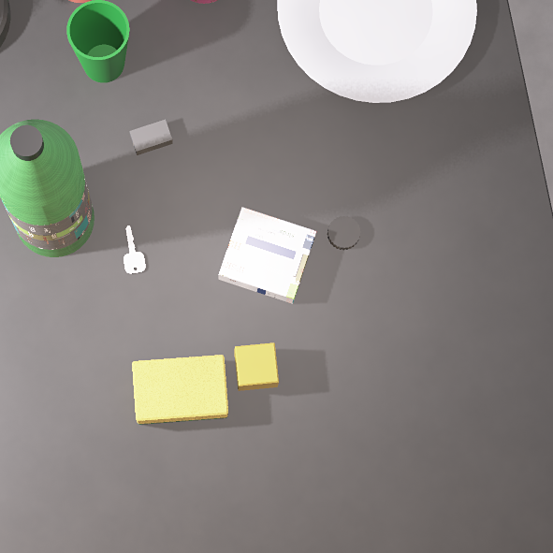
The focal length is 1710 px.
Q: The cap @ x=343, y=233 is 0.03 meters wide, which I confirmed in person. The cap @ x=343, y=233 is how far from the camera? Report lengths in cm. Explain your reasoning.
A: Real size = 3.0 cm (as stated)
Edge pixels: (327, 232), (359, 232)
Size in the image = 359 - 327 = 32 px
Depth = focal length * real size / size in the image = 1710 * 3.0 / 32 = 160.3 cm
